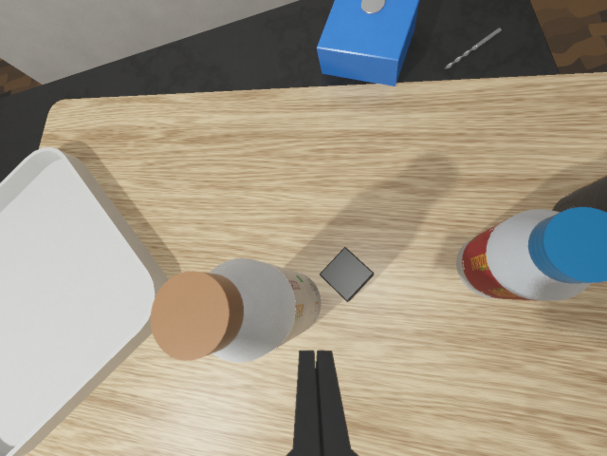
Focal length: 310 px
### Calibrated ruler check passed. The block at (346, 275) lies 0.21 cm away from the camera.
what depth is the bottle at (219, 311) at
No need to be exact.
Approximately 0.11 m.

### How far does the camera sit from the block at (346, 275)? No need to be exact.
That 0.21 cm doesn't fit this picture. I'd estimate 0.21 m.

